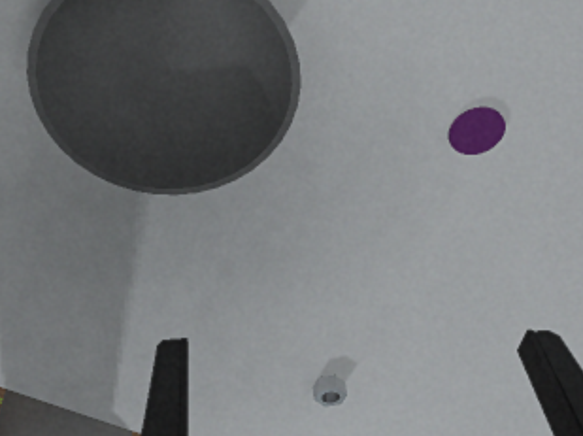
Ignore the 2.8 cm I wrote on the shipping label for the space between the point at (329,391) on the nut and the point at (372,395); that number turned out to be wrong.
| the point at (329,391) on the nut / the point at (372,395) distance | 3.3 cm |
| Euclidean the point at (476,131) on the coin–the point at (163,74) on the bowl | 12.5 cm |
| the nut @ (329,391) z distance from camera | 36.9 cm |
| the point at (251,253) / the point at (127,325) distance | 8 cm |
